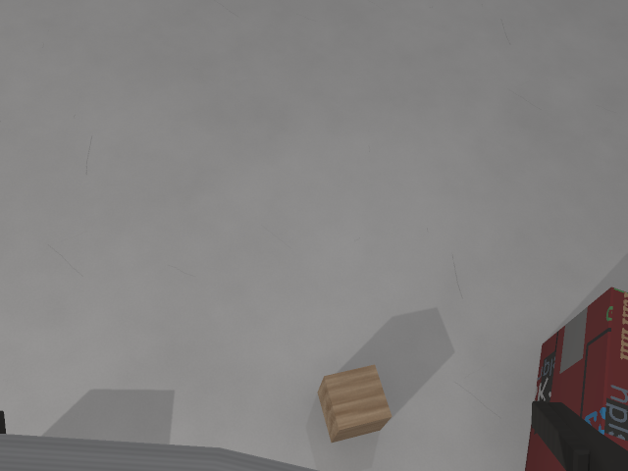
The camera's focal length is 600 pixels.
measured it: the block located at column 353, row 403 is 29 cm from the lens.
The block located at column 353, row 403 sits 29 cm from the camera.
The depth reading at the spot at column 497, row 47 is 48 cm.
